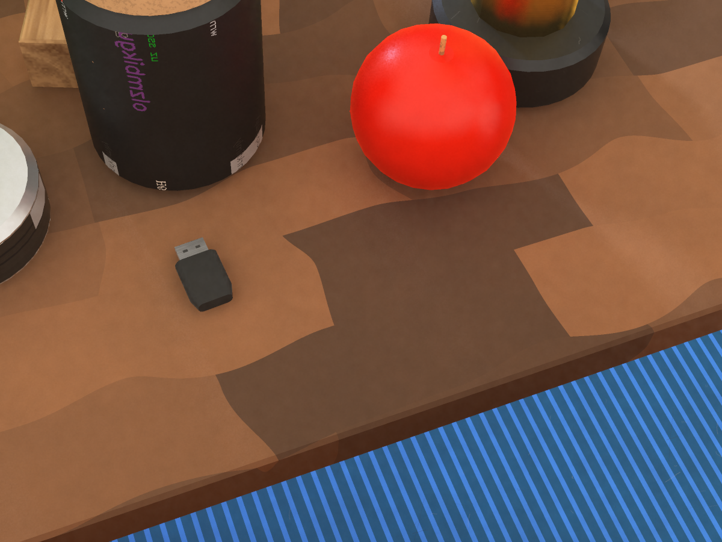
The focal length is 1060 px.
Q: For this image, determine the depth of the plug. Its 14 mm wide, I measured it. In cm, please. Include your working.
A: Physical size: about 1.4 cm (your figure)
Edge pixels: (182, 283), (222, 265)
Apparent size = sqrt((222 - 182)^2 + (283 - 265)^2) = 44 px
Distance from the camera = focal length * physical size / apparent size = 1060 * 1.4 / 44 = 33.7 cm
